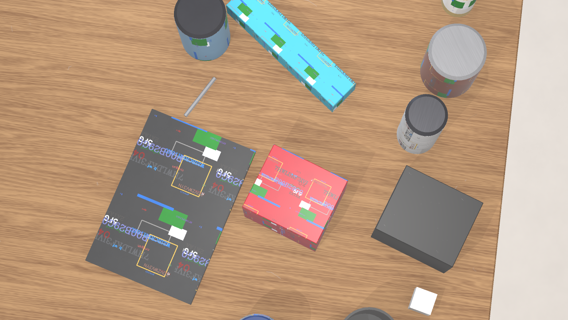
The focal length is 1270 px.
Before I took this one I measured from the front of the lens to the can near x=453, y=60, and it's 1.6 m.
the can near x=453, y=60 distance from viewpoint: 1.6 m
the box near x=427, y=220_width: 0.11 m
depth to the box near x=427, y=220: 1.58 m
